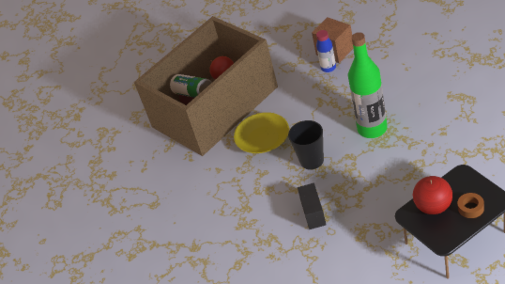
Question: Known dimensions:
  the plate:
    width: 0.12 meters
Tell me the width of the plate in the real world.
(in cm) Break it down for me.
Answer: Real span = 12.0 cm (your figure)
No estimate is needed, so the answer is 12.0 cm.
